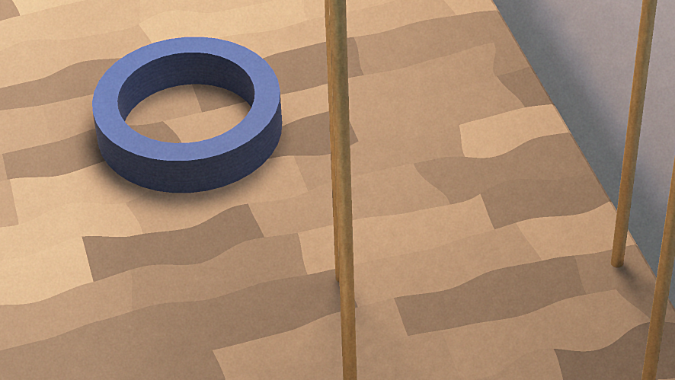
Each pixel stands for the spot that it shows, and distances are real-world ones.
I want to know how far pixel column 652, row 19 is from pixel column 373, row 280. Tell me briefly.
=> That's roughly 0.206 m.
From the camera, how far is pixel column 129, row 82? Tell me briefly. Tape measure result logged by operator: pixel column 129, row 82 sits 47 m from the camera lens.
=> 47 m can't be right. It looks like about 0.966 m.
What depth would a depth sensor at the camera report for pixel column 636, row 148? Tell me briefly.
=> 0.824 m or so.
